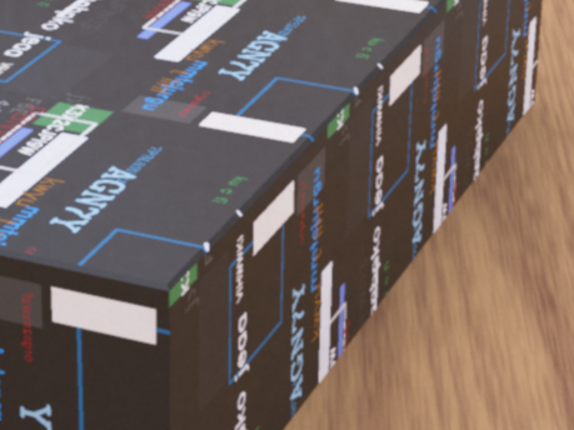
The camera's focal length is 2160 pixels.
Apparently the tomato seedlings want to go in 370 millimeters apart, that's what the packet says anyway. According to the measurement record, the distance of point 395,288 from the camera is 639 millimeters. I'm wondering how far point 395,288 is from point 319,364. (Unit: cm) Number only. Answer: 6.3
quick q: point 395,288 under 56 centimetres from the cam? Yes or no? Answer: no
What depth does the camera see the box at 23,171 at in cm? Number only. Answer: 52.3
